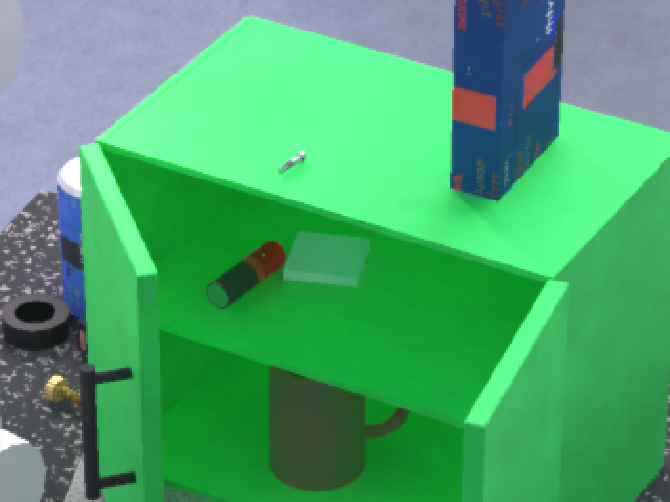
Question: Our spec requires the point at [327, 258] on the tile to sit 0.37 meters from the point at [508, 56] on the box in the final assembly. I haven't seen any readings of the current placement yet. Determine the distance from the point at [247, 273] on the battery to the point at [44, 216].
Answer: About 0.41 meters

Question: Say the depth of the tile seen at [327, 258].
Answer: About 2.6 meters

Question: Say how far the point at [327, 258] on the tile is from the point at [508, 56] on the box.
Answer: About 0.29 meters

